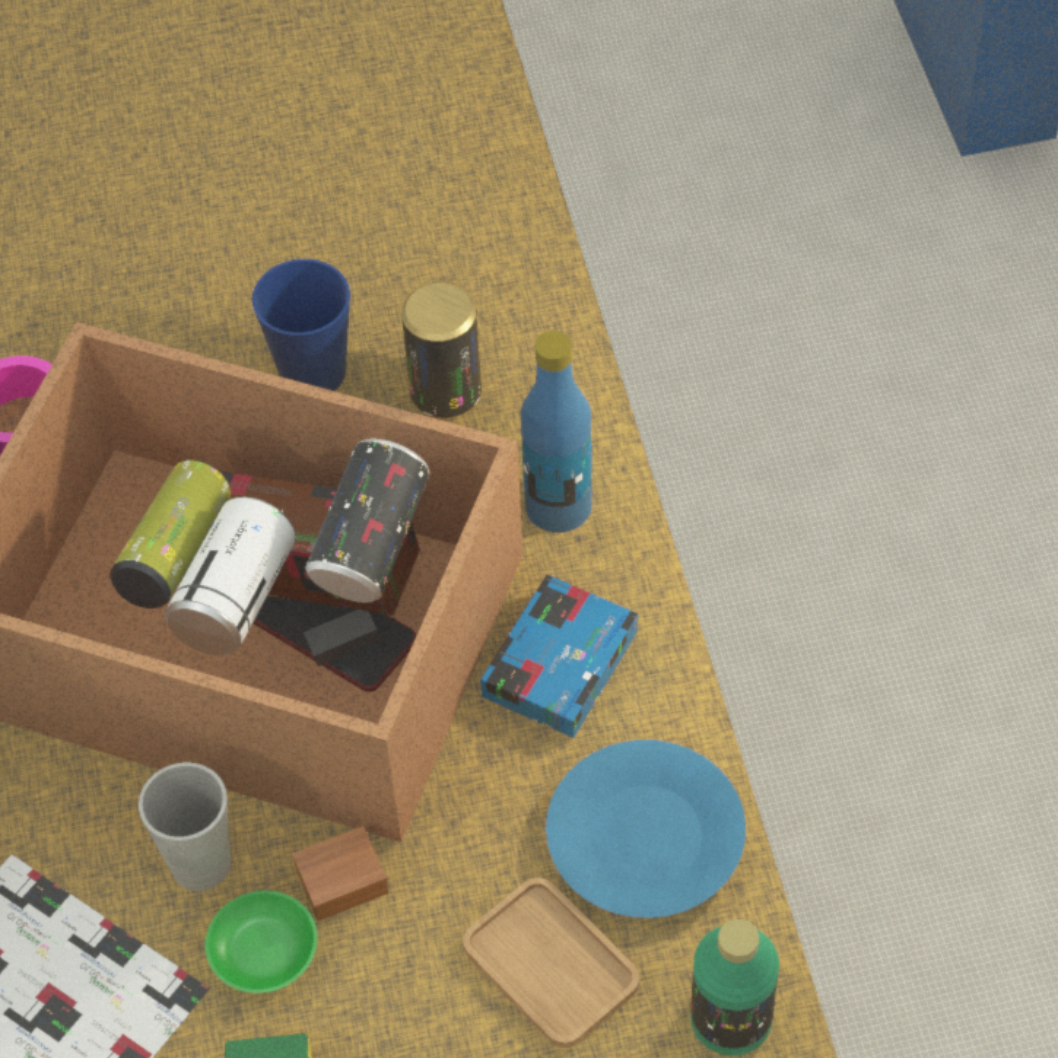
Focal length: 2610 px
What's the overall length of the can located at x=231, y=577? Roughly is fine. roughly 13cm
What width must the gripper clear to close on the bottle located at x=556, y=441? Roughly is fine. roughly 6cm
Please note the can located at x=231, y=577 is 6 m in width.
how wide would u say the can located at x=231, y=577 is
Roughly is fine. That 6 m doesn't fit this picture. I'd estimate 6cm.
